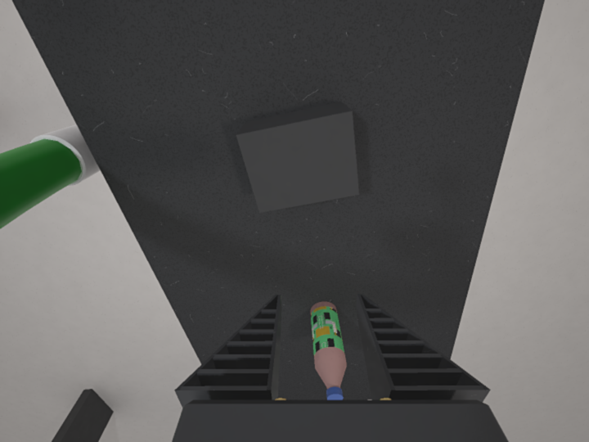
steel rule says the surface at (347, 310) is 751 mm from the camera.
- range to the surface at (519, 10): 418 mm
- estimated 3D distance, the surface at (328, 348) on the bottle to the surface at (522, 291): 1972 mm
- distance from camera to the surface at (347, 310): 751 mm
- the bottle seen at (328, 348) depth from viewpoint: 614 mm
